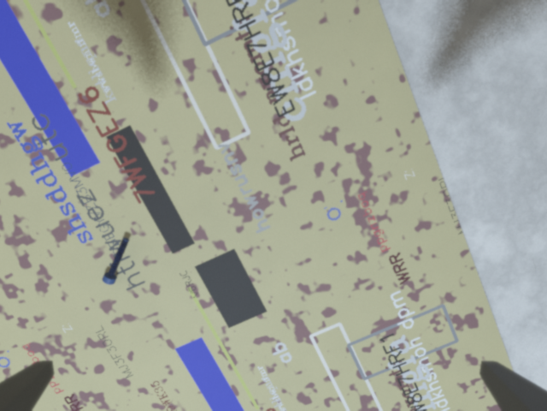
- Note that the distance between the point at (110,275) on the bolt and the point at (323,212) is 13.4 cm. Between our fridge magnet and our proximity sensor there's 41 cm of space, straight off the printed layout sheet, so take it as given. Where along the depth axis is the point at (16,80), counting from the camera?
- 24 cm
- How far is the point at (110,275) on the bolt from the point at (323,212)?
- 13.4 cm
